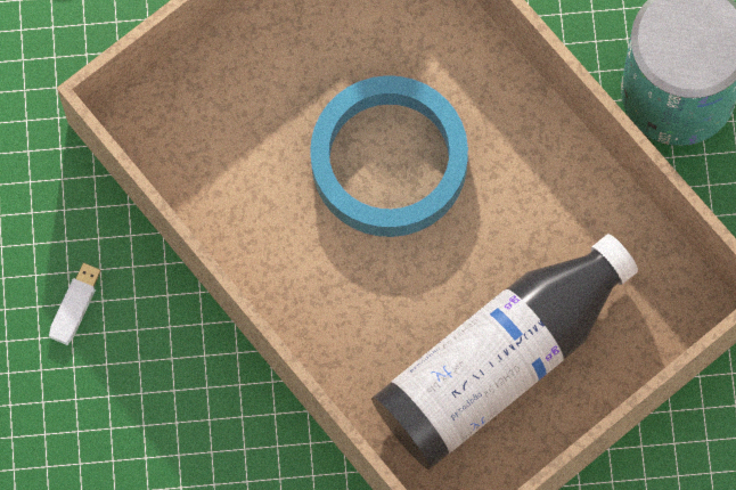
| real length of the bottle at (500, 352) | 18cm |
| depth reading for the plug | 212cm |
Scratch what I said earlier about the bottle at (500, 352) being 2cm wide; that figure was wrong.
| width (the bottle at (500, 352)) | 6cm |
